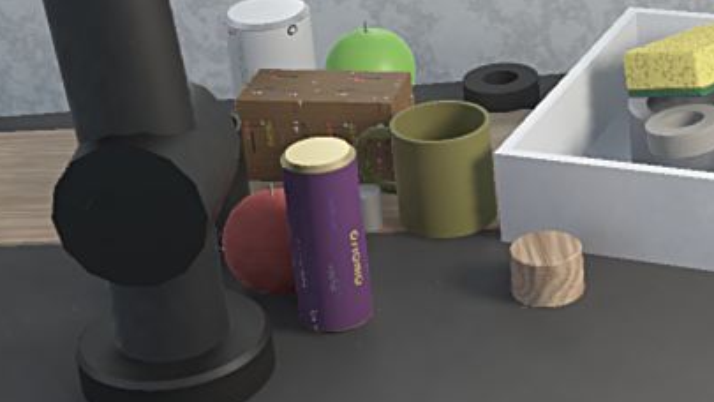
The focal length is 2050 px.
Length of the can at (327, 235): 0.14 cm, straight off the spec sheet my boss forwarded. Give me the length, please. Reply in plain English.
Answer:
I think there's been a mix-up: it looks like 0.14 meters, not 0.14 cm.
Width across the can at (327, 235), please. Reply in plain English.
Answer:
Maybe 0.05 meters.
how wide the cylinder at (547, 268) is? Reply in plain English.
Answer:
0.05 meters, roughly.
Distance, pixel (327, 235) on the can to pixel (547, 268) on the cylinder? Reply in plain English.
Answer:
I'd say 0.16 meters.
